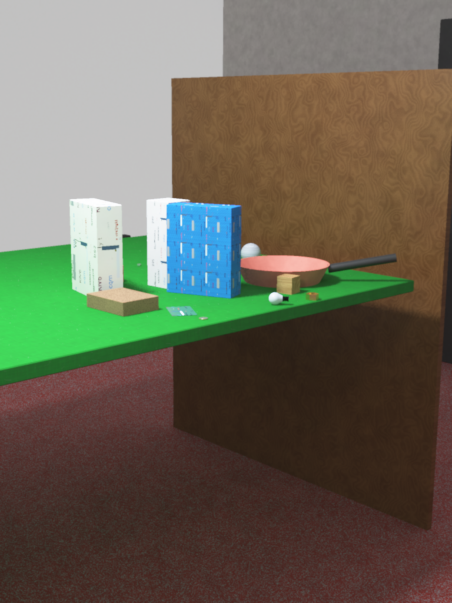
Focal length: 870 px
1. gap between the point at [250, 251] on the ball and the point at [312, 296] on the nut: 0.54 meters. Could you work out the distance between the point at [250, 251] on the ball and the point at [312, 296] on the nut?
0.54 meters, going by the figure you gave.
